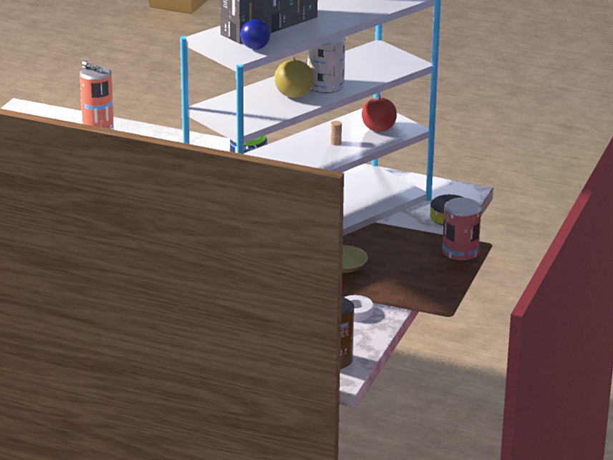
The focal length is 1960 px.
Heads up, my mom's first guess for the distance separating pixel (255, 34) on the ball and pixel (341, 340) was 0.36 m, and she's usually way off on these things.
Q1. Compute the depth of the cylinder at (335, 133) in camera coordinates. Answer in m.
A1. 4.01 m

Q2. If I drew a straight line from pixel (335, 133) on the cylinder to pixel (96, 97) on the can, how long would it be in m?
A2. 0.5 m

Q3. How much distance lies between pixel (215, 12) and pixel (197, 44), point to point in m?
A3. 3.16 m

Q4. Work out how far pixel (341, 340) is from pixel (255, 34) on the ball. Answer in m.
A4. 0.6 m

